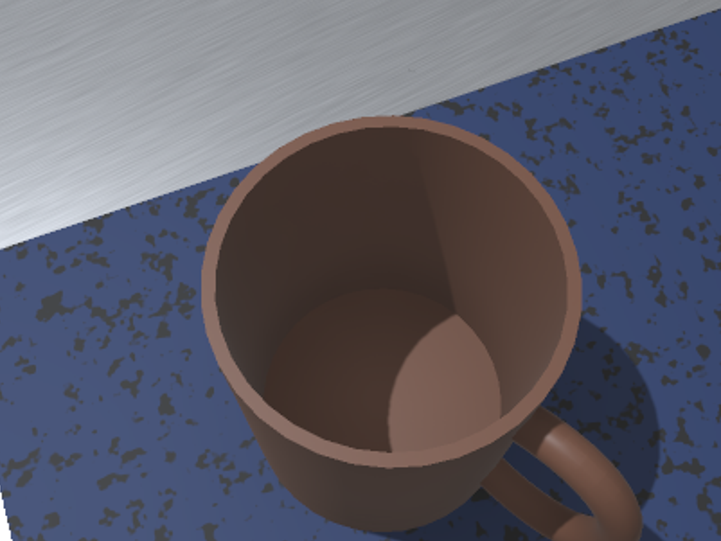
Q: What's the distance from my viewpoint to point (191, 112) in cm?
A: 32.4
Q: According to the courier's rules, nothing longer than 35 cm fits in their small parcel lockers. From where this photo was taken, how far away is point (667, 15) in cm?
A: 34.1
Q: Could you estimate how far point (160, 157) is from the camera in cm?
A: 31.7
